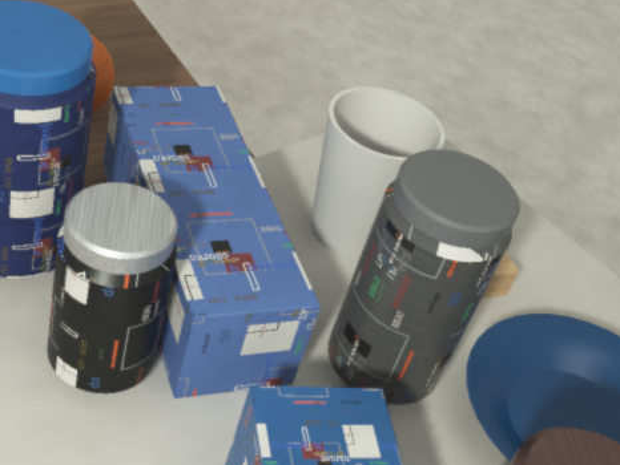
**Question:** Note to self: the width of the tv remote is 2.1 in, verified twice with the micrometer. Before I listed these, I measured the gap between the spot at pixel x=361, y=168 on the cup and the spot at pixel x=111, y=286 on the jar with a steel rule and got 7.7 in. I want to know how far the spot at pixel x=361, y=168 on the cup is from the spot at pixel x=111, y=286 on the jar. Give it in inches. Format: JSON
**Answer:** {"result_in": 7.7}

